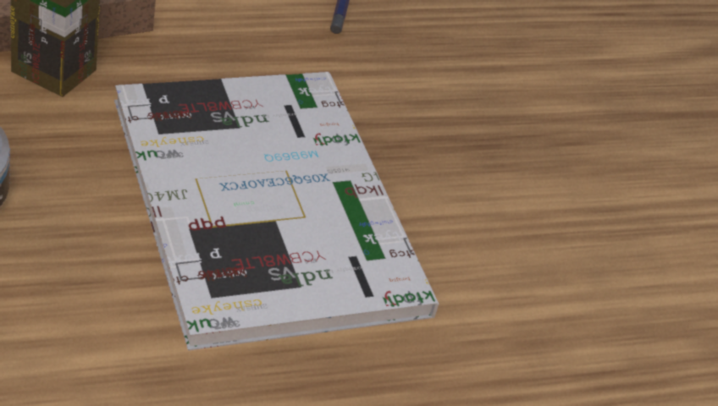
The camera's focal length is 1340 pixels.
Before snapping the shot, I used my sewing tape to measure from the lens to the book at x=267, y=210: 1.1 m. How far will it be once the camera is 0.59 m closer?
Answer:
0.51 m.
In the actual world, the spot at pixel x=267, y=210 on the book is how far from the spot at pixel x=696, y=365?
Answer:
0.369 m.
